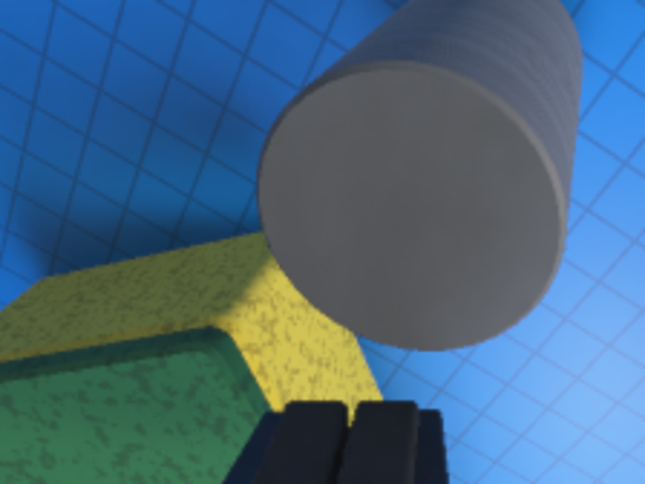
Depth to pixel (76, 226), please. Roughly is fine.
16 centimeters.

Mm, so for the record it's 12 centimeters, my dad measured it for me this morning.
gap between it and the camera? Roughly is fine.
12 centimeters.

